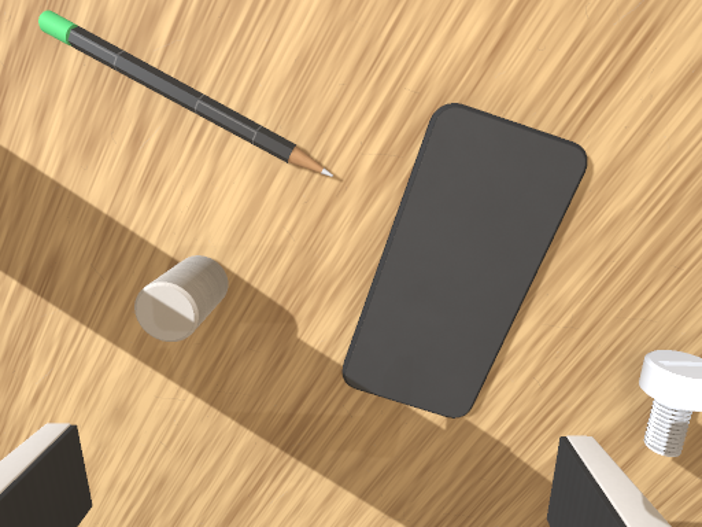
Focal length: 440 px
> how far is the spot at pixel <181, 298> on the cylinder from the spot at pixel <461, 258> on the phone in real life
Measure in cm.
Measured point to point, the spot at pixel <461, 258> on the phone and the spot at pixel <181, 298> on the cylinder are 12.5 centimeters apart.
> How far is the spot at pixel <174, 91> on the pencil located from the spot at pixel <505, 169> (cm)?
From the spot at pixel <174, 91> on the pencil to the spot at pixel <505, 169> it is 14.7 centimeters.
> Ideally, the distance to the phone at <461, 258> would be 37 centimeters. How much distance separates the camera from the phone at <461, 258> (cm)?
In camera coordinates, the phone at <461, 258> has a depth of 20.3 centimeters.
